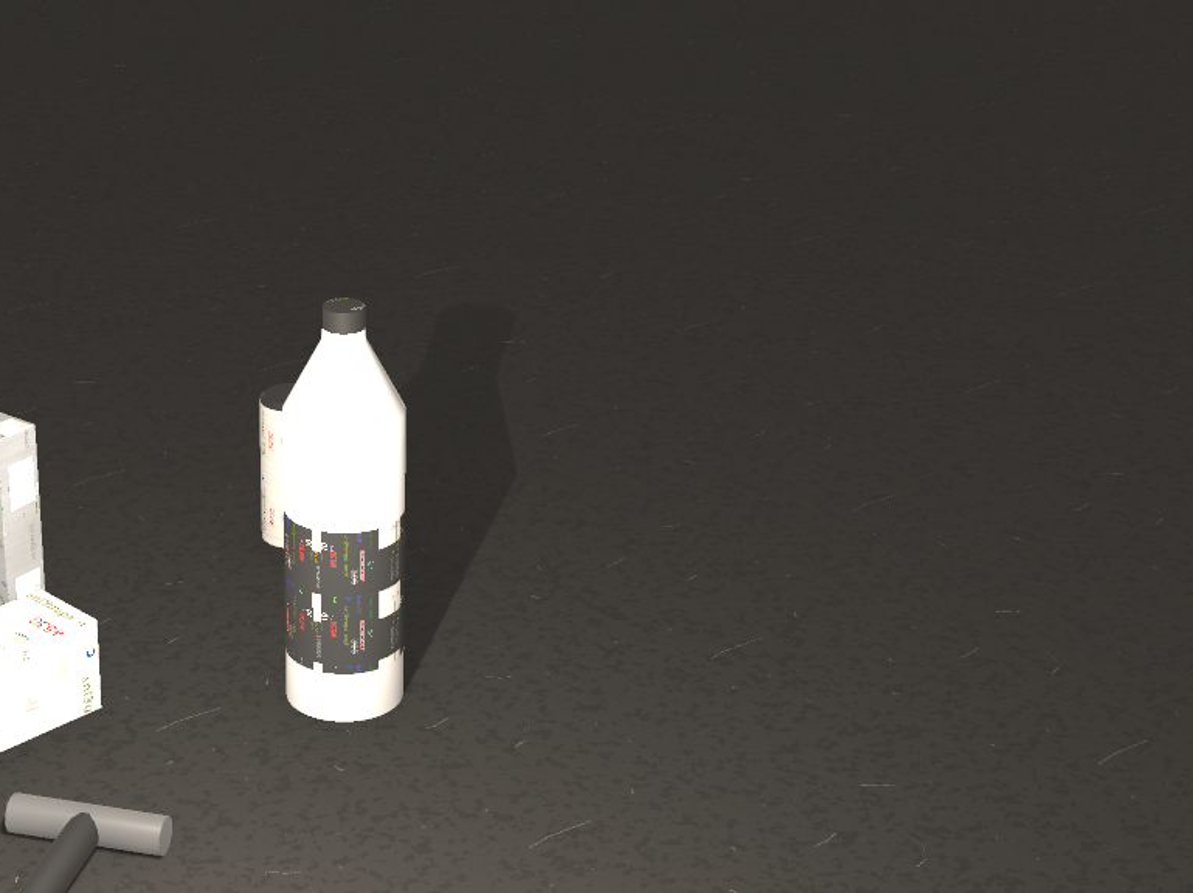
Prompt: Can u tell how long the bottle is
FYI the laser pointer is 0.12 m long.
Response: 0.32 m.

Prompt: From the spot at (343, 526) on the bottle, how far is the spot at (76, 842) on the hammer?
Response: 0.3 m.

